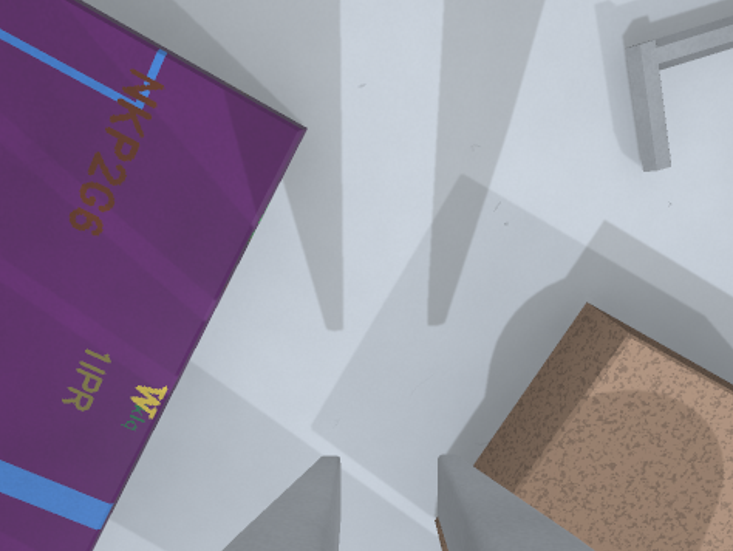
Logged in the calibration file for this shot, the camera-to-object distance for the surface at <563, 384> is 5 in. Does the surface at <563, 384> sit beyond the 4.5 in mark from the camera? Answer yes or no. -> Yes
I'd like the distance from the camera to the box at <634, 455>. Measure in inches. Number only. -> 4.8
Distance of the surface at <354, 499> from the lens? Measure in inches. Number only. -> 5.8
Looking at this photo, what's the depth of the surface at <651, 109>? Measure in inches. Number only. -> 4.7
